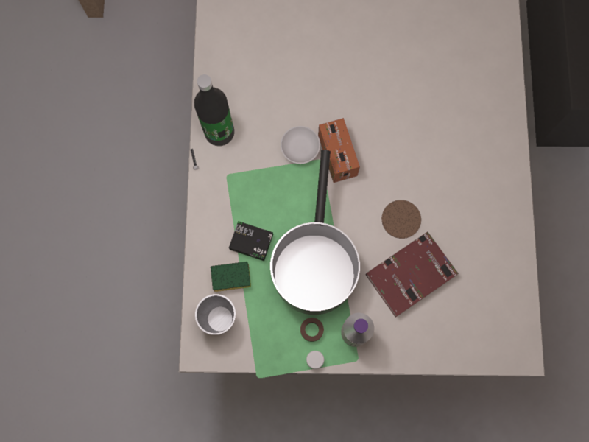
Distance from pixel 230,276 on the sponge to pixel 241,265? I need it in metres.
About 0.04 metres apart.

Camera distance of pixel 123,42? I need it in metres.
Roughly 2.6 metres.

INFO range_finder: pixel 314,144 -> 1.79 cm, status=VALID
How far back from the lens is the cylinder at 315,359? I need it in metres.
Maybe 1.65 metres.

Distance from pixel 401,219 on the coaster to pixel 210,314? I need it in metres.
Looks like 0.51 metres.

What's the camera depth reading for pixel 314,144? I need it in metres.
1.79 cm can't be right. It looks like about 1.79 metres.

